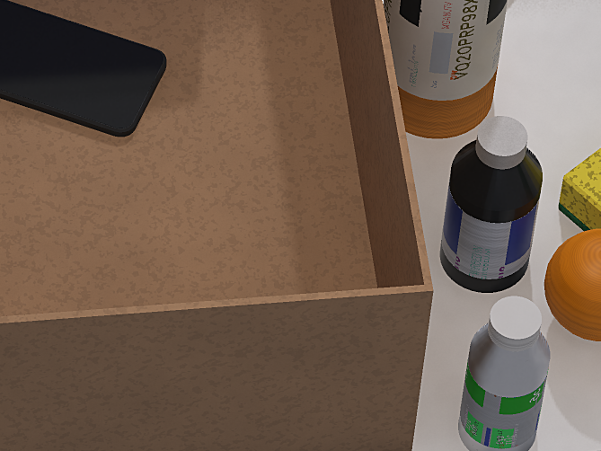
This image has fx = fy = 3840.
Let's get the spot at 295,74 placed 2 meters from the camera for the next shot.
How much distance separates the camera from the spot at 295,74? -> approximately 2.45 meters
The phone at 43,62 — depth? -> approximately 2.44 meters
